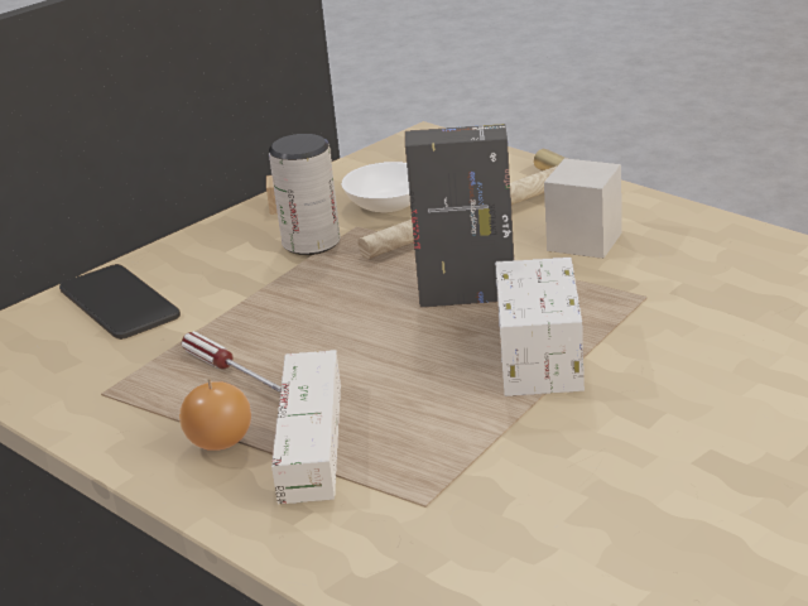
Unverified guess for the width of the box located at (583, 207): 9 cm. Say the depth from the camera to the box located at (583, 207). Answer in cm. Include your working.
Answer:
Physical size ≈ 8.4 cm
Opposite edges: (546, 208), (620, 208)
Size in pixels = 620 − 546 = 74 px
Focal length ≈ 1450 px
Distance = focal length × physical size / size in pixels = 1450 × 8.4 / 74 = 164.6 cm
